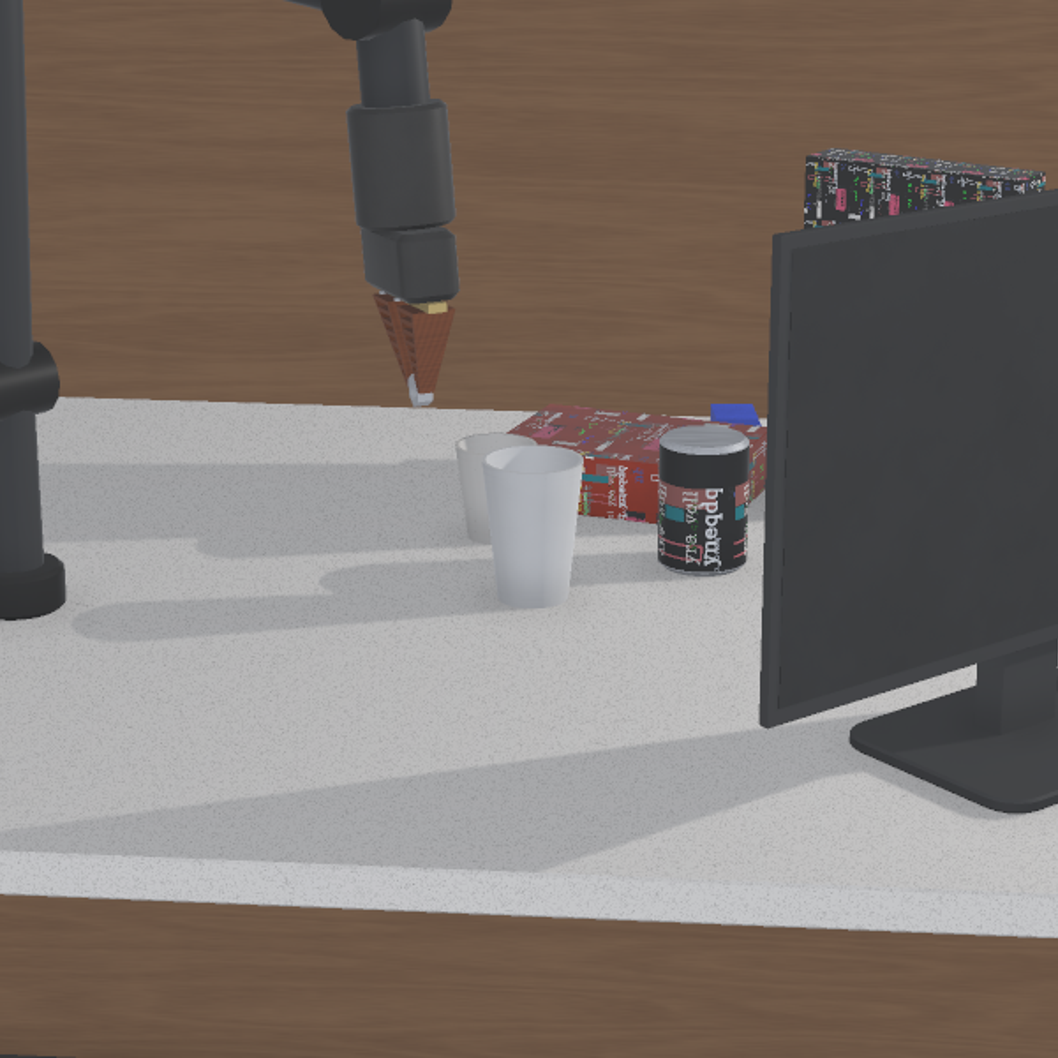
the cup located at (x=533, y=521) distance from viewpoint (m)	2.09
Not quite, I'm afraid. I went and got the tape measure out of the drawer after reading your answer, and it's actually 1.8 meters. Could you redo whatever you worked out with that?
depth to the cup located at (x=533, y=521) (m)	1.8
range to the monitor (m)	1.54
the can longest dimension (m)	0.11
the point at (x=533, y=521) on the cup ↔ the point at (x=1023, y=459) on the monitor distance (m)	0.4
